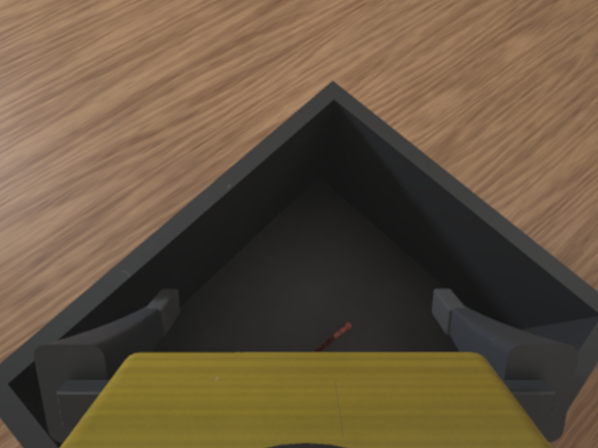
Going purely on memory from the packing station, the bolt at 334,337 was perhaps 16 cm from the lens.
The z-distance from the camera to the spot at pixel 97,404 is 9 cm.
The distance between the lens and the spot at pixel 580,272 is 26 cm.
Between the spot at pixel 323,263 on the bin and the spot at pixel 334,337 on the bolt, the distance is 5 cm.
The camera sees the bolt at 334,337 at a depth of 23 cm.
